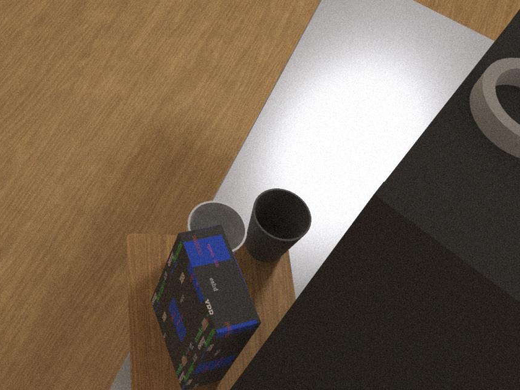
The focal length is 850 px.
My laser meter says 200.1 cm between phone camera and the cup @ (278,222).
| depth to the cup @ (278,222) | 200.1 cm |
